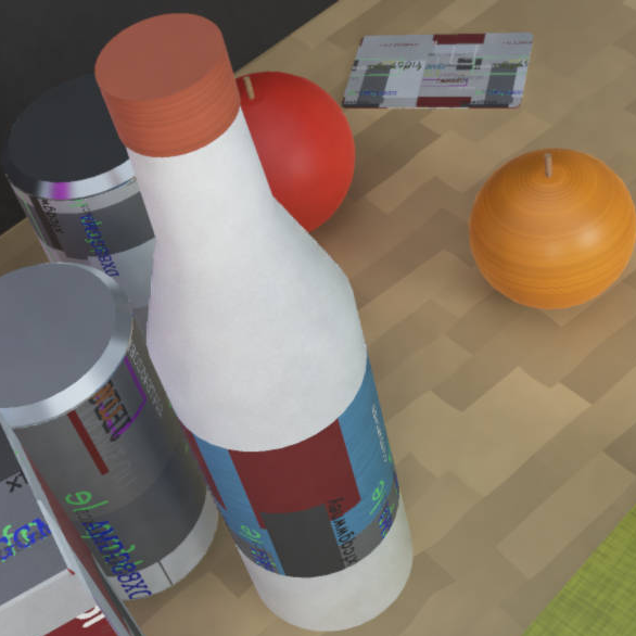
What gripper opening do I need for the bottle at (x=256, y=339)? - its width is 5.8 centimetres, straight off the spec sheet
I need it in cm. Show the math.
Real size = 5.8 cm (as stated)
No estimate is needed, so the answer is 5.8 cm.
